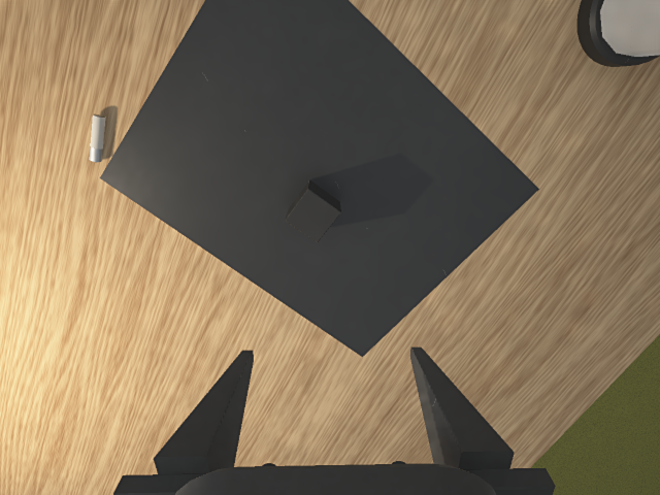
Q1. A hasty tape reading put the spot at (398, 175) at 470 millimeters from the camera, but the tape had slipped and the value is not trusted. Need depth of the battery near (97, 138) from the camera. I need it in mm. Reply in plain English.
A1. The z-distance from the camera to the battery near (97, 138) is 357mm.

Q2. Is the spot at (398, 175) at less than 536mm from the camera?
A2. yes

